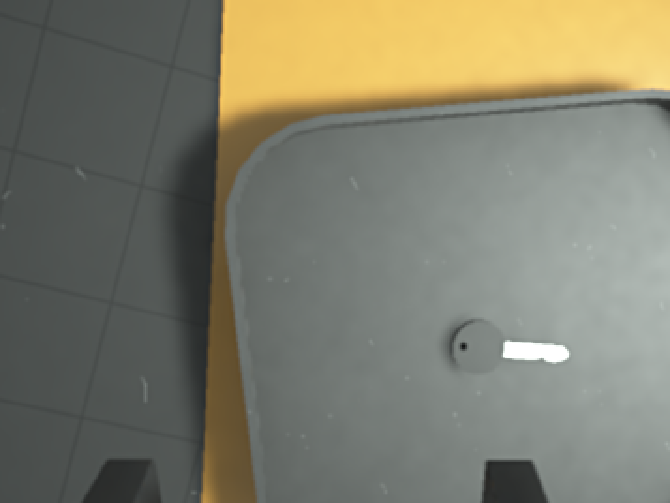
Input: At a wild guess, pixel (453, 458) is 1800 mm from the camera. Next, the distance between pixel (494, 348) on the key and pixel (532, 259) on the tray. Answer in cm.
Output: 4.8 cm
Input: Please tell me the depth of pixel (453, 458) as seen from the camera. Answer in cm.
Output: 34.7 cm
